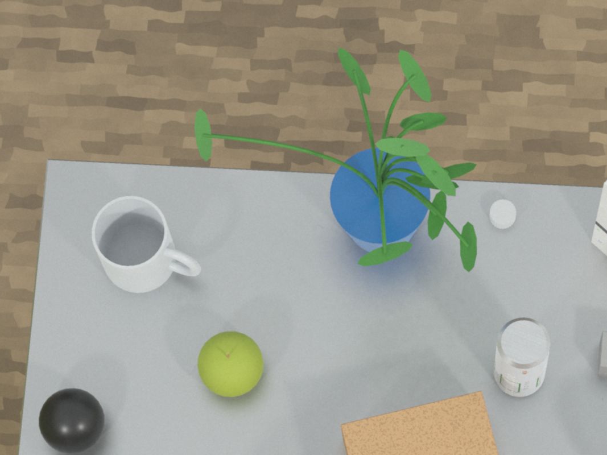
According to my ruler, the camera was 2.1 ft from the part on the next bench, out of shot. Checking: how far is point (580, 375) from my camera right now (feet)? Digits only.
8.7
